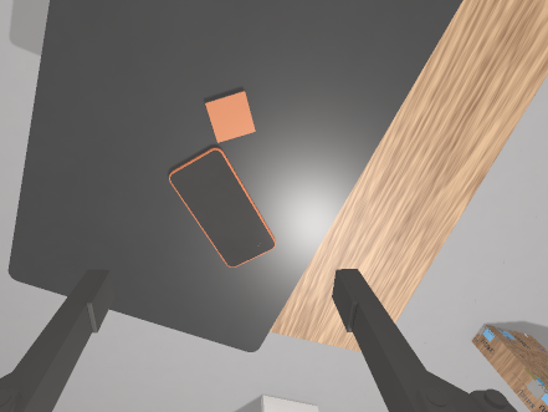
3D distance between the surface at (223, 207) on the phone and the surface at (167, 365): 143 centimeters
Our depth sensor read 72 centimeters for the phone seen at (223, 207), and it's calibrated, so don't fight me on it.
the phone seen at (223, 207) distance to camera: 72 centimeters
